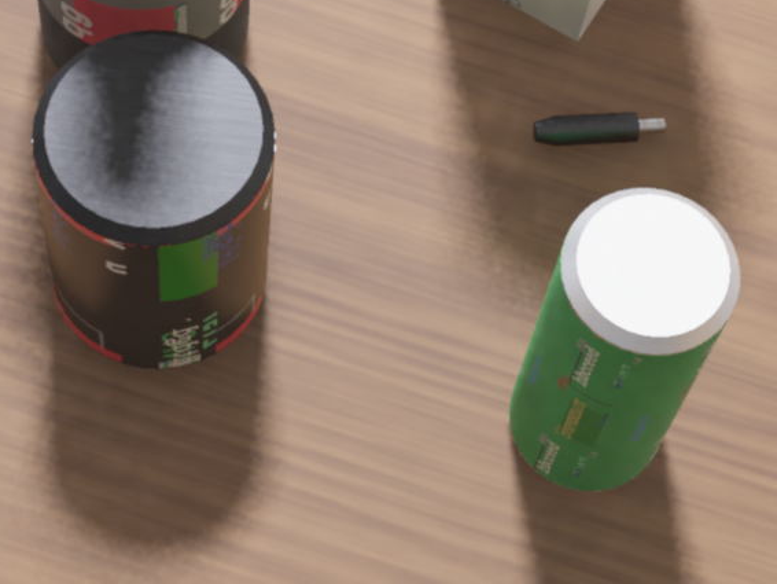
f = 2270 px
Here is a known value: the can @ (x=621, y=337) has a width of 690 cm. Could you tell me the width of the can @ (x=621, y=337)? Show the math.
690 cm can't be right, so I'll go by the picture.
Distance from the camera ≈ 68.2 cm
Edge pixels: (544, 302), (695, 378)
Size in pixels = √((695 − 544)² + (378 − 302)²) = 169 px
Real size = distance from the camera × size in pixels ÷ focal length = 68.2 × 169 ÷ 2270 = 5.1 cm
